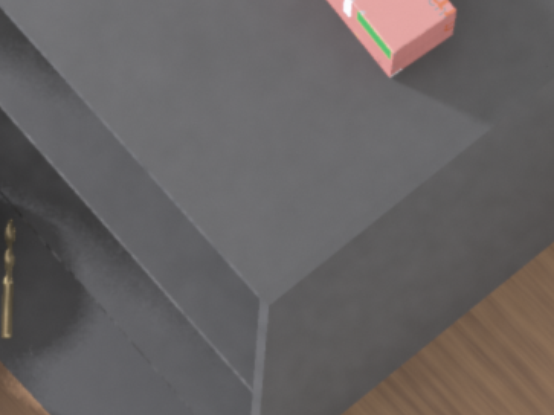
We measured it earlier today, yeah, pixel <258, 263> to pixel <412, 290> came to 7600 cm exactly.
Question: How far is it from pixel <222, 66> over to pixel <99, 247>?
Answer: 38 cm.

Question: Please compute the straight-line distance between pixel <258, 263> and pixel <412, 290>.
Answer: That 7600 cm doesn't fit this picture. I'd estimate 24 cm.

